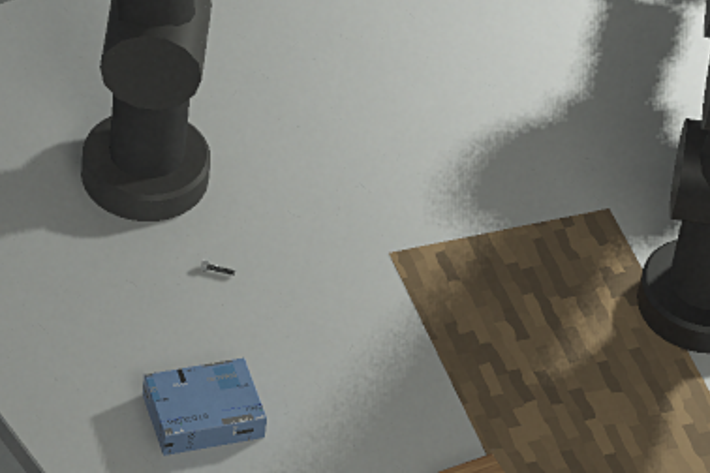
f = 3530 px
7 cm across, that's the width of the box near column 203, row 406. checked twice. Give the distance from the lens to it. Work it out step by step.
Physical span = 7.0 cm, as given
Endpoints: (150, 415), (258, 396)
Span in pixels = √((258 − 150)² + (415 − 396)²) = 110 px
Distance = focal length × physical span ÷ span in pixels = 3530 × 7.0 ÷ 110 = 224.6 cm
